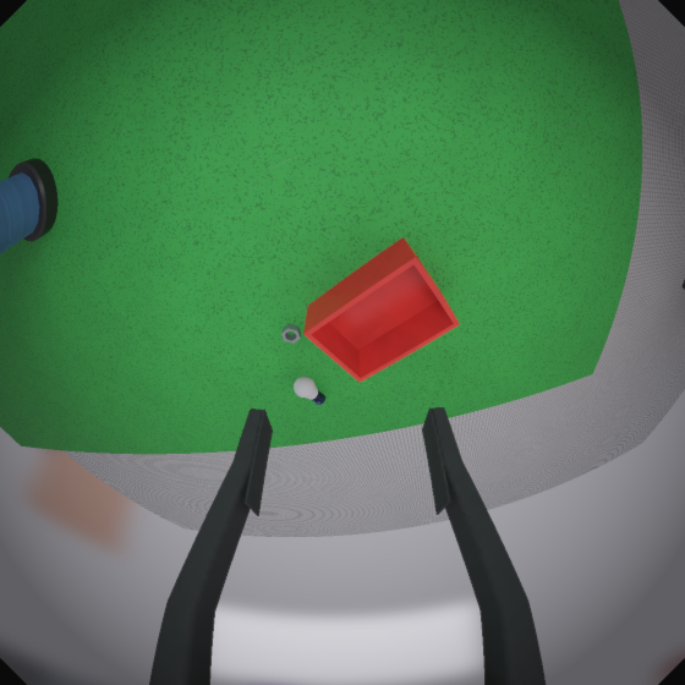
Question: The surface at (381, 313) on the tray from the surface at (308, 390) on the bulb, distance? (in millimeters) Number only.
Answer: 112

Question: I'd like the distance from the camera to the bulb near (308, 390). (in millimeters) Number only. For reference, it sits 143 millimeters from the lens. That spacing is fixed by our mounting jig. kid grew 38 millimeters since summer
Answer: 143

